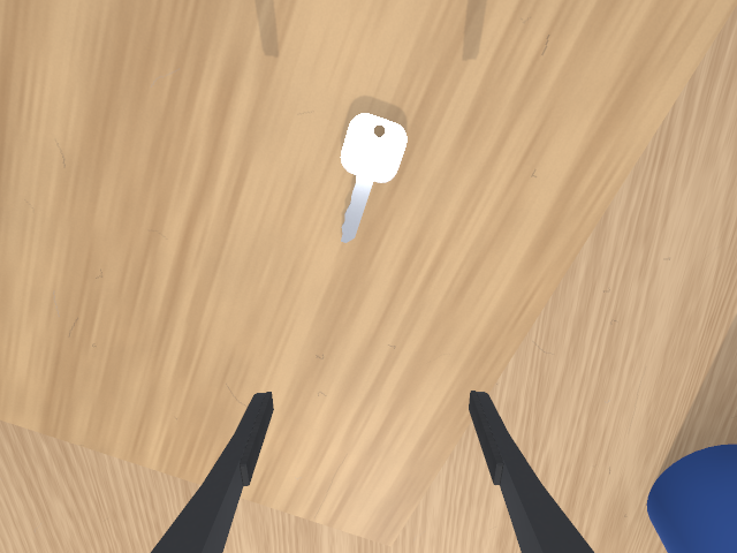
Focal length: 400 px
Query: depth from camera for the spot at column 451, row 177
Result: ~0.147 m
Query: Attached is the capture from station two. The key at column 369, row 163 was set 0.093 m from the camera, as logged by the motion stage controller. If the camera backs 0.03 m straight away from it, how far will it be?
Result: 0.123 m
